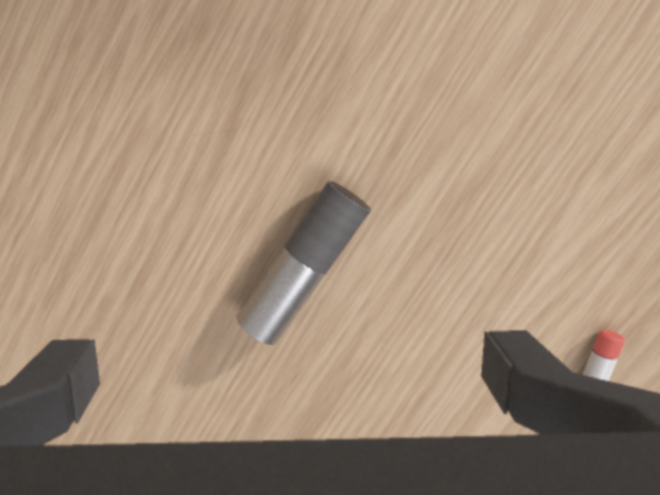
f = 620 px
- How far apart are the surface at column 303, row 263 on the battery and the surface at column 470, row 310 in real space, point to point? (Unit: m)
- 0.085 m
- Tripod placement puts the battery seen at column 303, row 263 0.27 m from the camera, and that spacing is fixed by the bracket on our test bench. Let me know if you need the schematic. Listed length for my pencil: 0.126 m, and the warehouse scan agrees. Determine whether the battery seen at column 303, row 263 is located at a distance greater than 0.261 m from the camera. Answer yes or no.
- Yes
